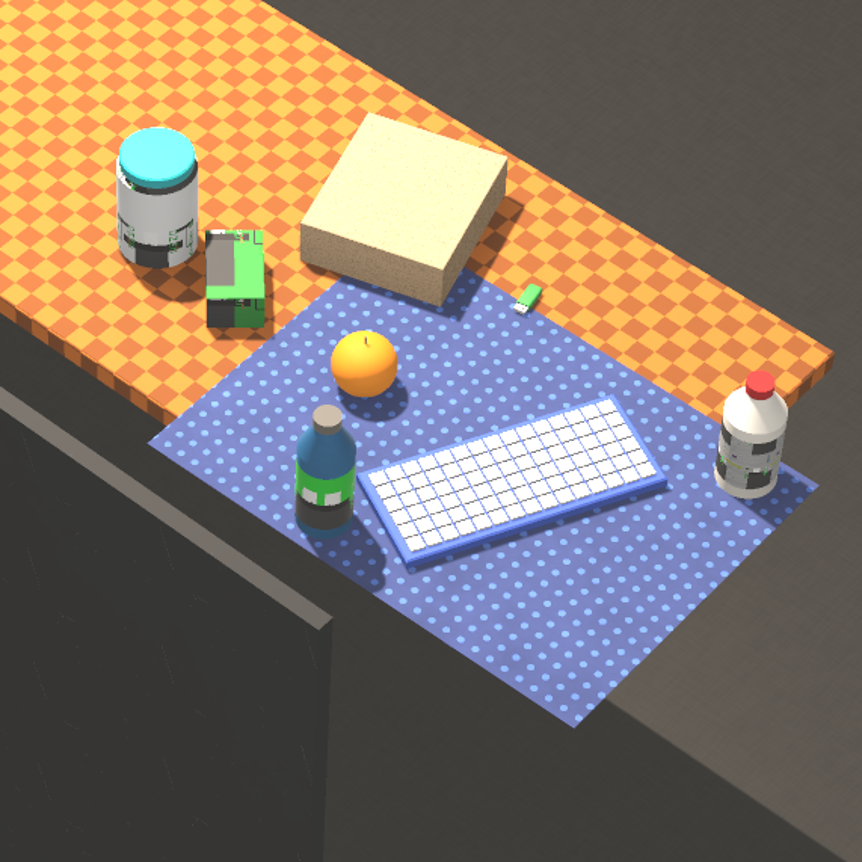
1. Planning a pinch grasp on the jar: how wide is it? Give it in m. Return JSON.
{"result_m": 0.09}
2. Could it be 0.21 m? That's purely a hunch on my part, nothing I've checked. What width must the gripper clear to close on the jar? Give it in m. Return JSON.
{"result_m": 0.09}
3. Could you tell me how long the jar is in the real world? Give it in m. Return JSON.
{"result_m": 0.16}
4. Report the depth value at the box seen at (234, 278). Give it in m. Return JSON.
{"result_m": 4.33}
